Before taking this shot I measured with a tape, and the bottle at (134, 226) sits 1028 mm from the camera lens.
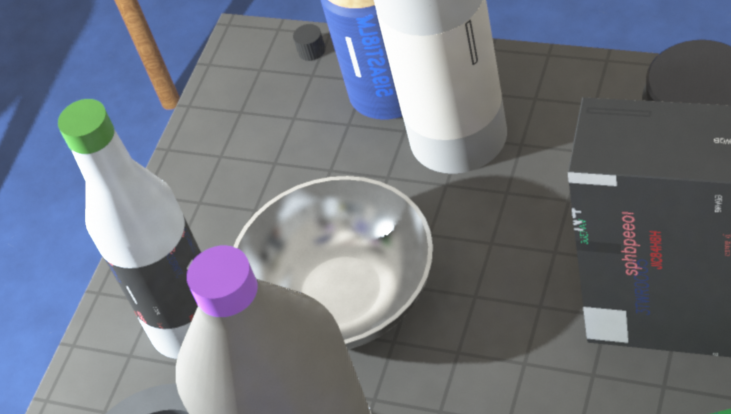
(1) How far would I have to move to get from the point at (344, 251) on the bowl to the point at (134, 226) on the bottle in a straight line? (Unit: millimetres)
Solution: 223 mm.
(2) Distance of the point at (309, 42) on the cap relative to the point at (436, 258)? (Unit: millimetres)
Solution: 275 mm.
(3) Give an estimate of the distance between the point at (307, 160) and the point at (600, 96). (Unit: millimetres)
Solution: 269 mm.
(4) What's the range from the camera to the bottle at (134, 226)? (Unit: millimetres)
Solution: 1028 mm.
